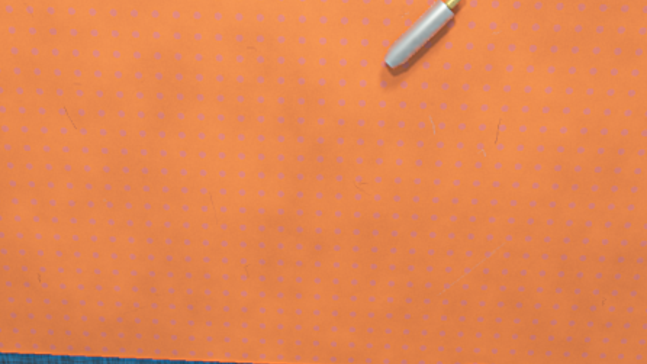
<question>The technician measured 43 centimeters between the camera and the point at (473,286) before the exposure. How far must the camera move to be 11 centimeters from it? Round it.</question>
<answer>32 centimeters</answer>
